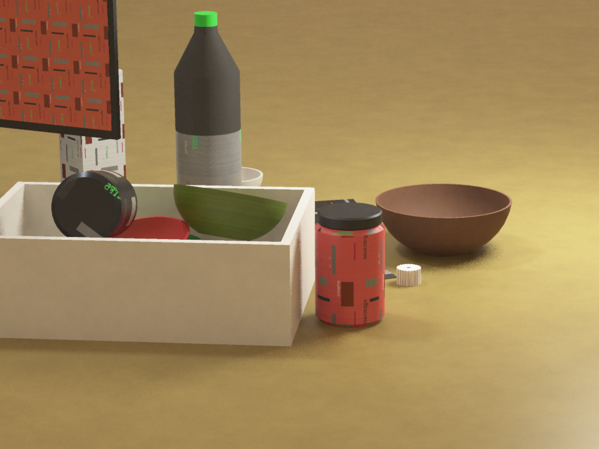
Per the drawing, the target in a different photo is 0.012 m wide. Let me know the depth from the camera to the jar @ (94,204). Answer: 2.19 m
